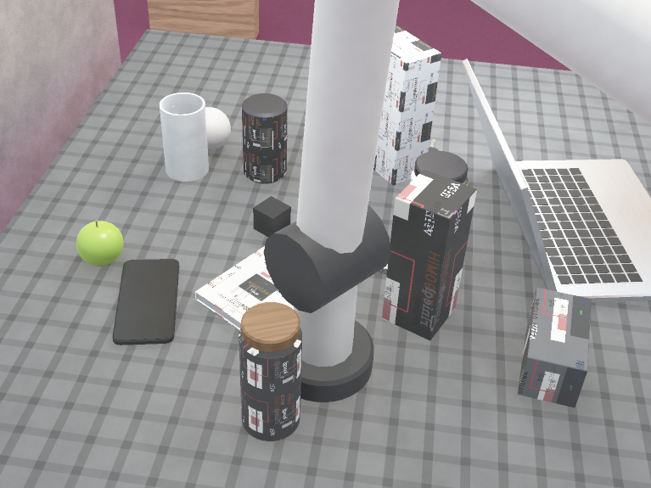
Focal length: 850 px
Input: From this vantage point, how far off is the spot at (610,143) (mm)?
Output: About 1402 mm.
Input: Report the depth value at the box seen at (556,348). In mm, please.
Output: About 947 mm.
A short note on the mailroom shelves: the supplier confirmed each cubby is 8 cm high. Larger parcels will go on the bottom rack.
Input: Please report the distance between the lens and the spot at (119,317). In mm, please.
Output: About 1034 mm.
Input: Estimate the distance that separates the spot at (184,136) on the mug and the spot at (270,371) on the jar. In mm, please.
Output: About 503 mm.
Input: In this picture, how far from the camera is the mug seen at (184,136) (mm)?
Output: About 1223 mm.
